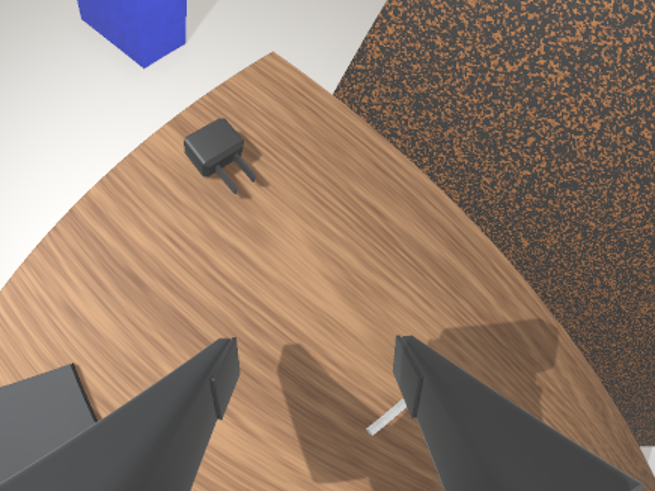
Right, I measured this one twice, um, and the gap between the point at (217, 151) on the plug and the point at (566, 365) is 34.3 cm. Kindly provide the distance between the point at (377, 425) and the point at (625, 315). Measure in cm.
67.8

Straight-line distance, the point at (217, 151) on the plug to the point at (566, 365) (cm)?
34.3

